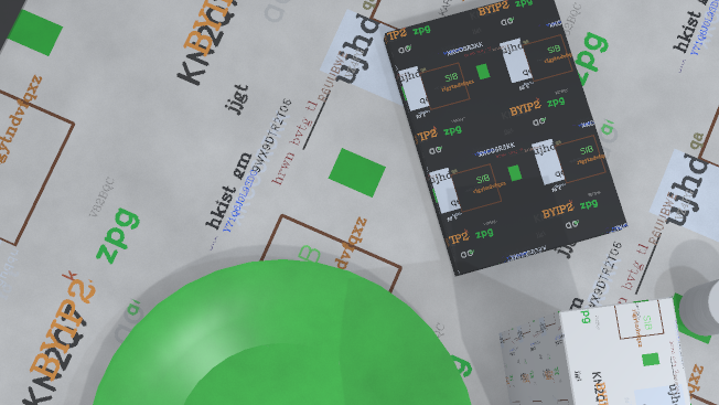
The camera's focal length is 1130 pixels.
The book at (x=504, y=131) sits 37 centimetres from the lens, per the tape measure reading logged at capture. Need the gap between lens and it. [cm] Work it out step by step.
Depth = 37.0 cm, as given
So the depth is 37.0 cm.
